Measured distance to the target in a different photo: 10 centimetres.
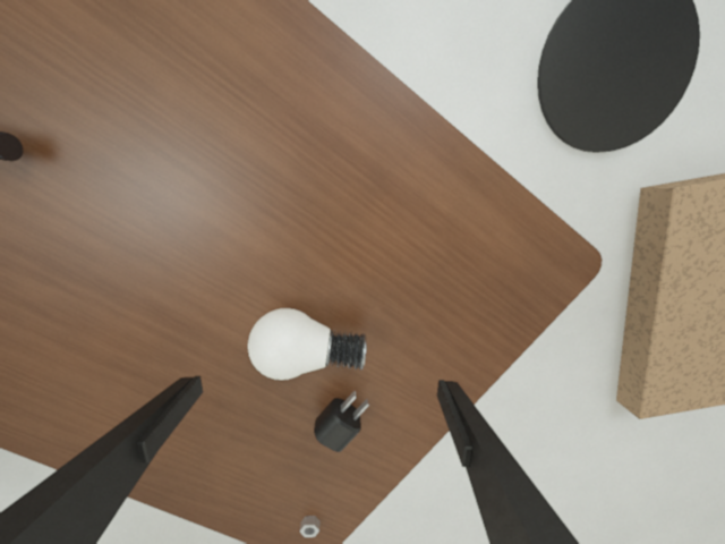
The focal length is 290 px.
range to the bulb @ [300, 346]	18.3 centimetres
